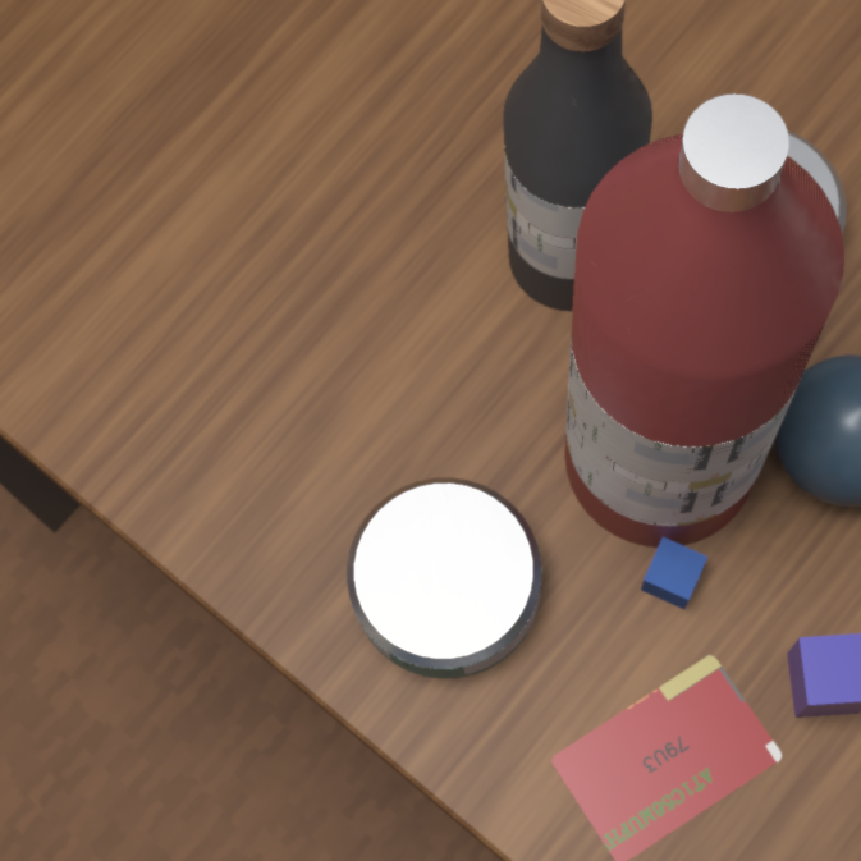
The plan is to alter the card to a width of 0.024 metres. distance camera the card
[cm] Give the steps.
Real span: about 5.4 cm
Edge pixels: (631, 704), (701, 812)
Span in pixels = sqrt((701 - 631)^2 + (812 - 704)^2) = 129 px
Focal length: about 1710 px
Distance = focal length * real span / span in pixels = 1710 * 5.4 / 129 = 71.6 cm
